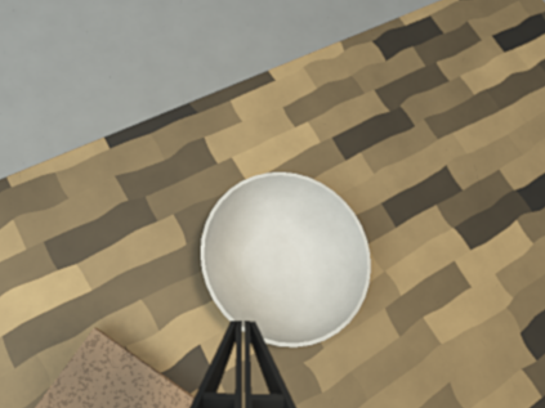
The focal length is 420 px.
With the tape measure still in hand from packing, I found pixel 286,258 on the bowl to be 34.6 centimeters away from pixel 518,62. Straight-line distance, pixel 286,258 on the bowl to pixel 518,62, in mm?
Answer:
346 mm
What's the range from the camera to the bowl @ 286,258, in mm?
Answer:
344 mm.
